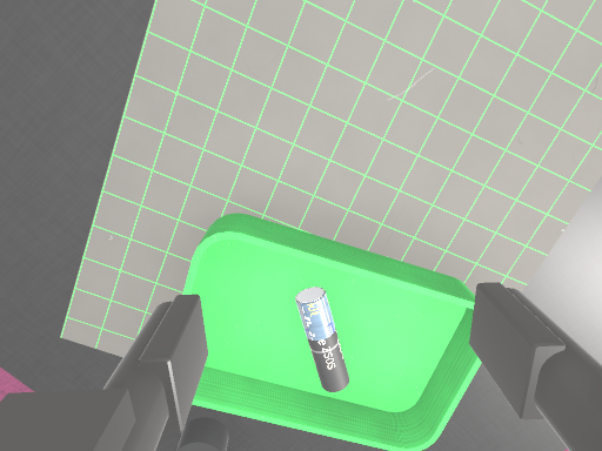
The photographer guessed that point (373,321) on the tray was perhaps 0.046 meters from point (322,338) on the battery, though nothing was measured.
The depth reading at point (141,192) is 0.214 meters.
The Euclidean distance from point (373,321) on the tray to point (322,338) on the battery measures 0.038 meters.
